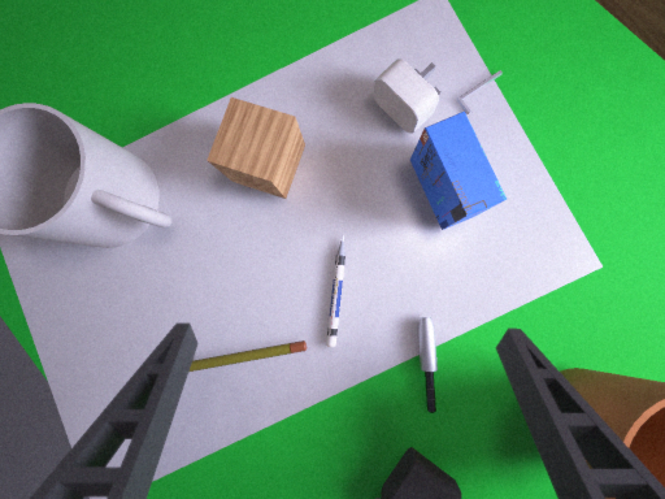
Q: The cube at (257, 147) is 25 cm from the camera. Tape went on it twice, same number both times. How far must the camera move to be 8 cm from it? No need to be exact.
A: It works out to 17 cm.
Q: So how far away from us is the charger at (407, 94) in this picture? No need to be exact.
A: 26 cm from the camera.
